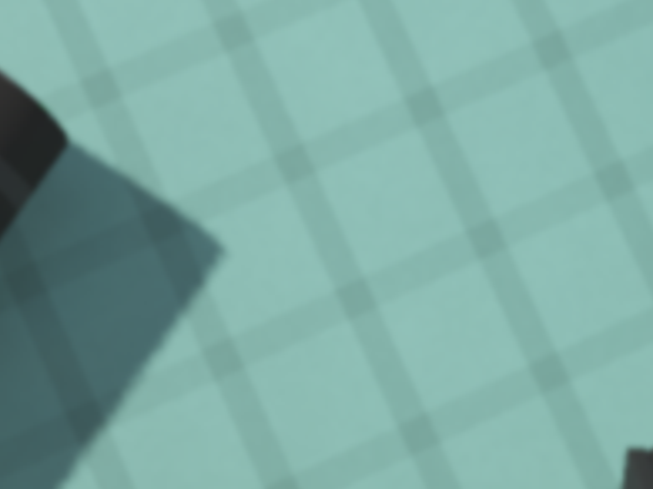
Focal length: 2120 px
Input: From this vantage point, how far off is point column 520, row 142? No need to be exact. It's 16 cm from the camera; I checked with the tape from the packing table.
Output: 16 cm.
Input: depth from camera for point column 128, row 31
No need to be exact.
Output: 16 cm.
